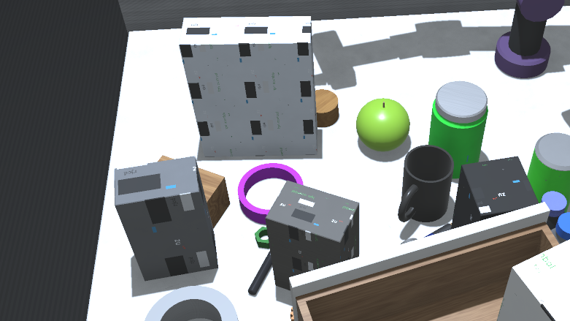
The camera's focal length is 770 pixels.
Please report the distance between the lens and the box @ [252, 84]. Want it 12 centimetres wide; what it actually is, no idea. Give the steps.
Physical size ≈ 17.1 cm
Opposite edges: (188, 87), (314, 85)
Size in the image = √((314 - 188)² + (87 - 85)²) = 126 px
Depth = focal length × physical size / size in the image = 770 × 17.1 / 126 = 104.5 cm
